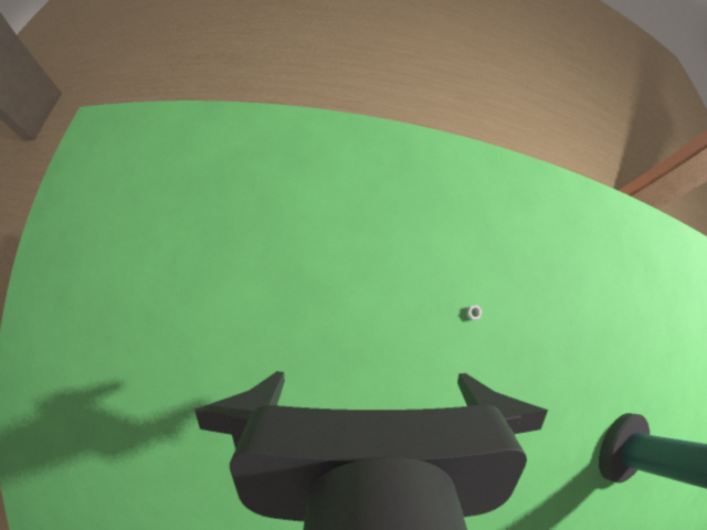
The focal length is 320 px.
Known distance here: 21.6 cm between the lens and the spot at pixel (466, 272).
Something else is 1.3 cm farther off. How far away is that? 22.9 cm
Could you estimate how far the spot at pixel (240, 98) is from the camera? 96.3 cm
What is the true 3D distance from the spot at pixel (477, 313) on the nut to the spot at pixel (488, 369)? 4 cm
